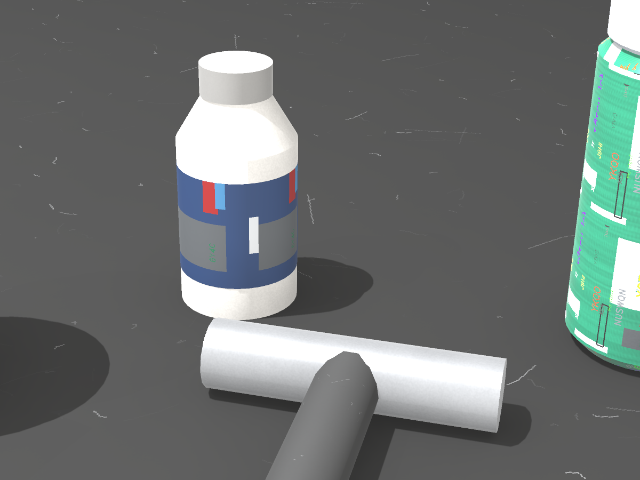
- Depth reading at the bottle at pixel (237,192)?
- 472mm
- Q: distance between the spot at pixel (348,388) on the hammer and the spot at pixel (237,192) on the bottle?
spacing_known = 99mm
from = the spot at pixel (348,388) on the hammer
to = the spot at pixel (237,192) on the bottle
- 99mm
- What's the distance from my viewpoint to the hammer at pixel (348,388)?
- 386mm
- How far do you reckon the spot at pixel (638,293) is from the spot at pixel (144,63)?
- 436mm
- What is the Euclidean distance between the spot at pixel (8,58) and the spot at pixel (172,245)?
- 305mm
